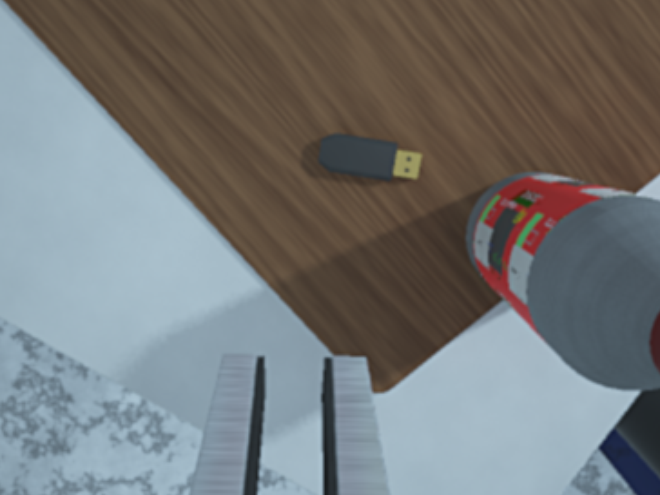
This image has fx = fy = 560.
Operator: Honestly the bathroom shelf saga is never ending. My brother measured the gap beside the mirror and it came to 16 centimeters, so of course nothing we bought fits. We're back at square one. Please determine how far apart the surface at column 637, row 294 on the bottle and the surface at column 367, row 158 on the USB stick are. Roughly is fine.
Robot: 14 centimeters.
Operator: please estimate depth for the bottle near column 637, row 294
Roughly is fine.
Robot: 15 centimeters.
